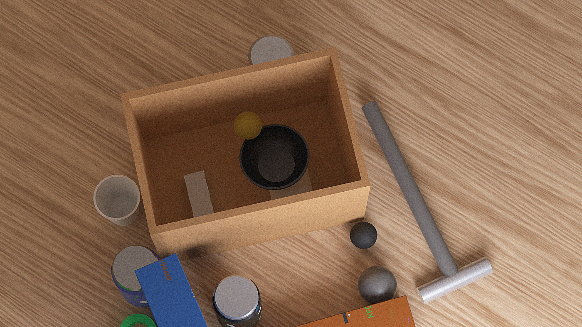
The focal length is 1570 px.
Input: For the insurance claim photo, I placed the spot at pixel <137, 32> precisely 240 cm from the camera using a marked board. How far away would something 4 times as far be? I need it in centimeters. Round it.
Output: 960 cm
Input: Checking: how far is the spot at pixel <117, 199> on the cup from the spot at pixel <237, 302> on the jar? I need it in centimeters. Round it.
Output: 28 cm
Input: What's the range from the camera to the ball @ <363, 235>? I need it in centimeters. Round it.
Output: 228 cm
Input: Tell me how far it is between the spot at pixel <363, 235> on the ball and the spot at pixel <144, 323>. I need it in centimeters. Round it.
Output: 34 cm
